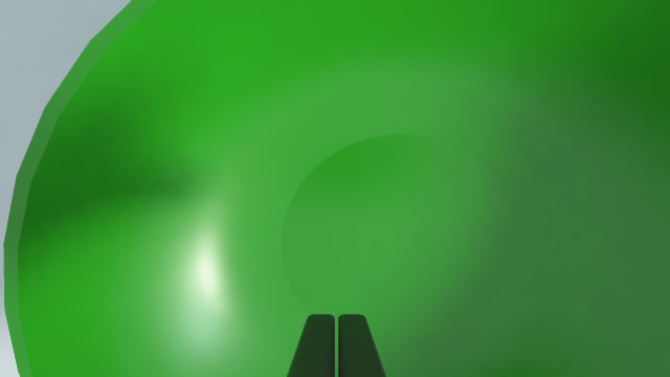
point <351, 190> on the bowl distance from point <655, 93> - 83 millimetres
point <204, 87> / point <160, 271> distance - 57 millimetres
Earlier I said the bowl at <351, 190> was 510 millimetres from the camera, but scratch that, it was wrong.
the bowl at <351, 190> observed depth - 158 millimetres
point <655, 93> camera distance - 121 millimetres
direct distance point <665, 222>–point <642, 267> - 16 millimetres
